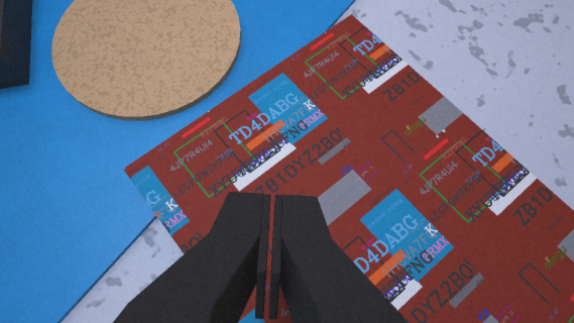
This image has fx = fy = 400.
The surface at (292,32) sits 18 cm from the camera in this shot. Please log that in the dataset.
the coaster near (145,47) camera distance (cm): 17
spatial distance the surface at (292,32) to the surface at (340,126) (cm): 6
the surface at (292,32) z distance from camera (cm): 18
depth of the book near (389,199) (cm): 14
